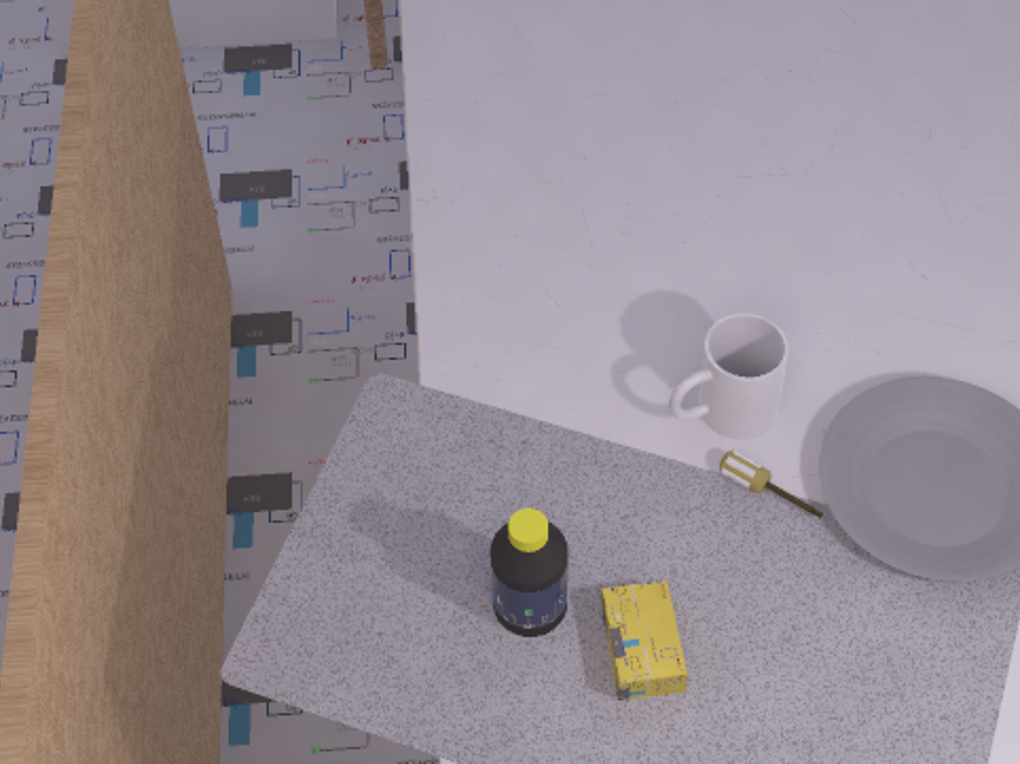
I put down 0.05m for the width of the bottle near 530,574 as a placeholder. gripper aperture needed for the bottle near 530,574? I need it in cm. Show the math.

Depth ≈ 140.1 cm
Endpoints: (492, 572), (566, 572)
Apparent span = 566 - 492 = 74 px
Focal length ≈ 1850 px
True span = depth × apparent span / focal length = 140.1 × 74 / 1850 = 5.6 cm
